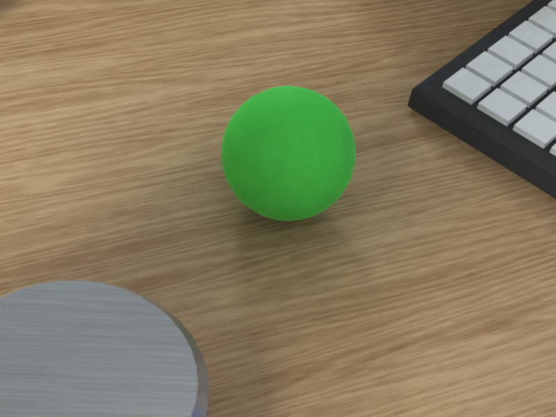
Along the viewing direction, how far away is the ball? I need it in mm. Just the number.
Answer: 399
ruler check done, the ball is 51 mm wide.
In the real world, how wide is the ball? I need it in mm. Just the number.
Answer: 51
